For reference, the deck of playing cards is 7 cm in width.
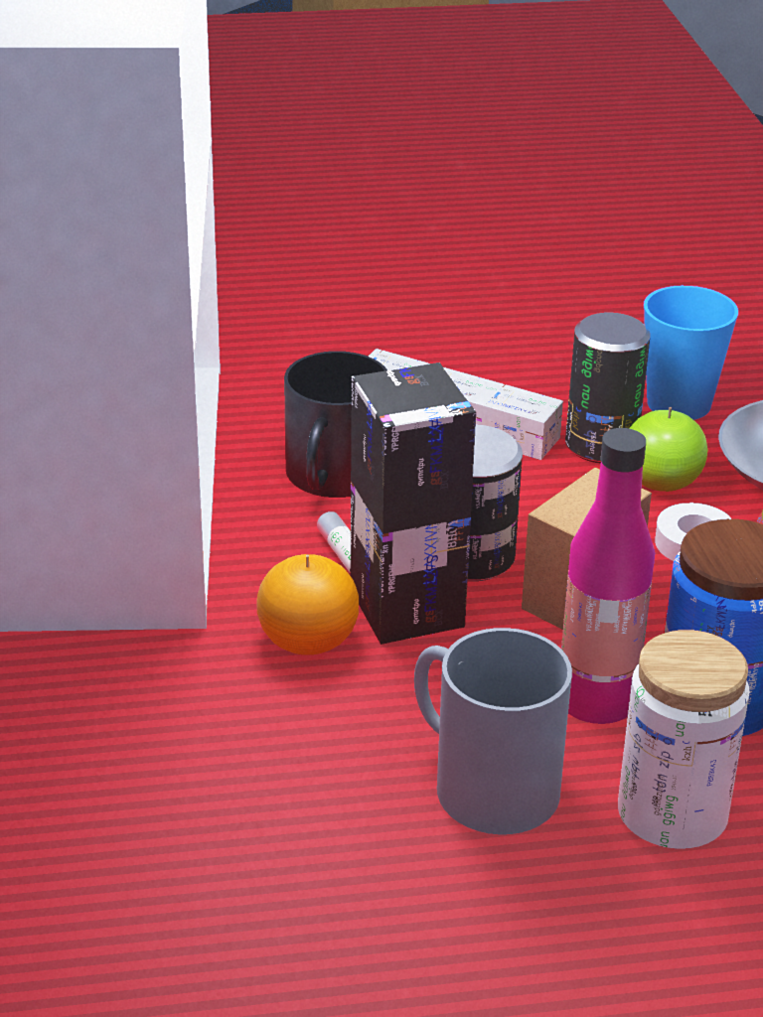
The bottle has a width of 6 cm.
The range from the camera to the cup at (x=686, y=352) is 169 cm.
